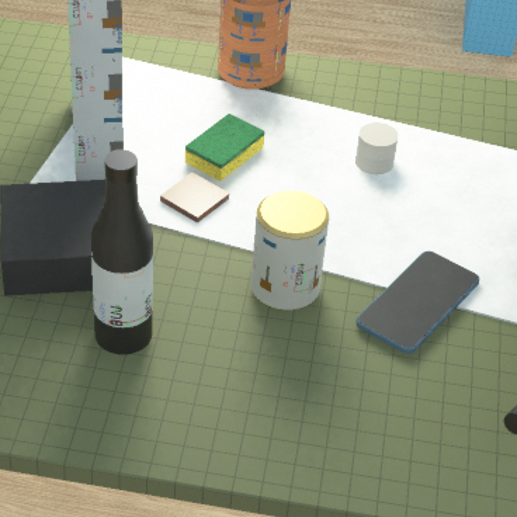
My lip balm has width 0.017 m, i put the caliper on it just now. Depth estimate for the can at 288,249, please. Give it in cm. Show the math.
Actual size ≈ 7.1 cm
Endpoints: (253, 247), (323, 253)
Size in pixels = √((323 - 253)² + (253 - 247)²) = 70 px
Focal length ≈ 1320 px
Depth = focal length × actual size / size in pixels = 1320 × 7.1 / 70 = 133.9 cm
